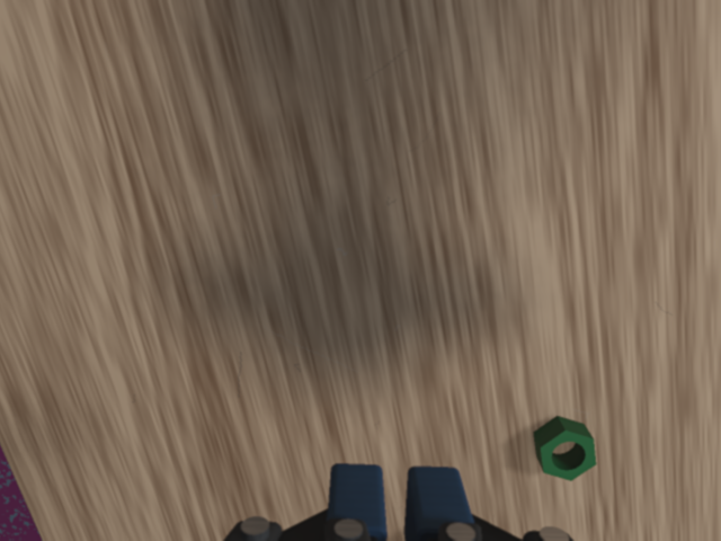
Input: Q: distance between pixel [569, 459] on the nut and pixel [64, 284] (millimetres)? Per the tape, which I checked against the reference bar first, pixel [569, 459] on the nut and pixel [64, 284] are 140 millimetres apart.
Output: 140 millimetres
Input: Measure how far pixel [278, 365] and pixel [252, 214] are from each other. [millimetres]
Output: About 41 millimetres
